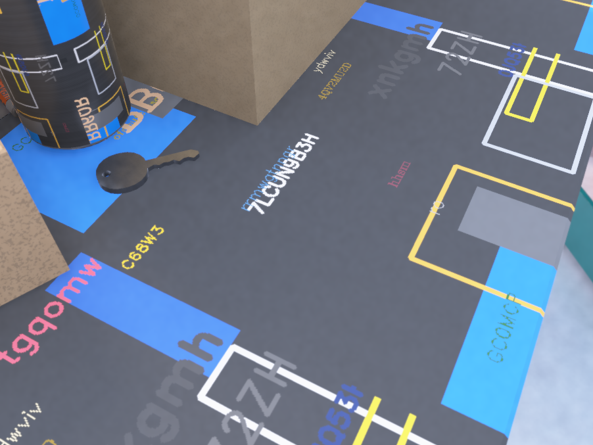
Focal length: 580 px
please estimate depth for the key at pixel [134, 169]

0.269 meters

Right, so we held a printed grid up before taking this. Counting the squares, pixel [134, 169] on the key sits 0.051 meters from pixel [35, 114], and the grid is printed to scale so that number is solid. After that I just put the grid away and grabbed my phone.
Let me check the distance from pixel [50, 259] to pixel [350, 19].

0.234 meters

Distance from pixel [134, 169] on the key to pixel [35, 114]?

0.051 meters

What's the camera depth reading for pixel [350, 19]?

0.361 meters

